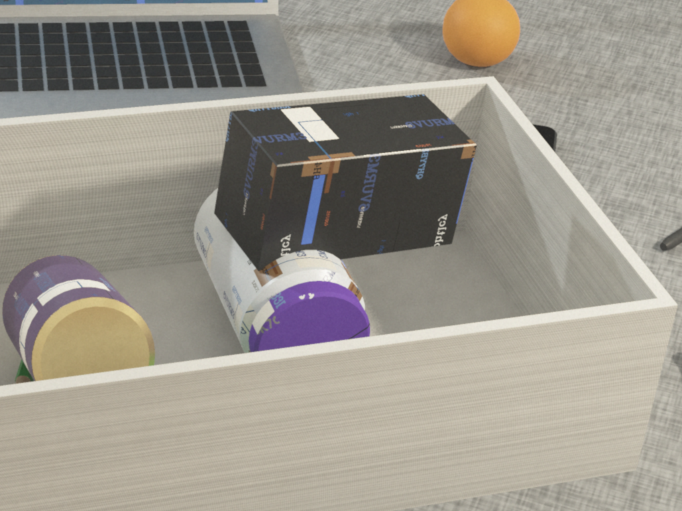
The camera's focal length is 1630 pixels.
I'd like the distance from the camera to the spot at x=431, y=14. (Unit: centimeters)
142.6 cm
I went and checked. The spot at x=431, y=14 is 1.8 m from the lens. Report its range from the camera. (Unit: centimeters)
180 cm
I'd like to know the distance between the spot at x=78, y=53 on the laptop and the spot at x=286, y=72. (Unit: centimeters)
20.8 cm
